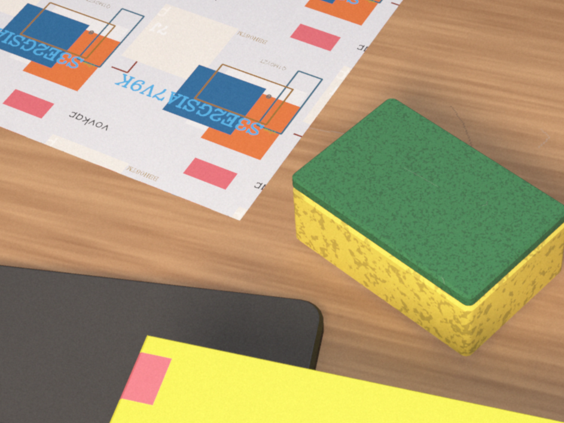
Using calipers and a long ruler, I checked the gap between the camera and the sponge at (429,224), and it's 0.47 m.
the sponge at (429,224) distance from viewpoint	0.47 m
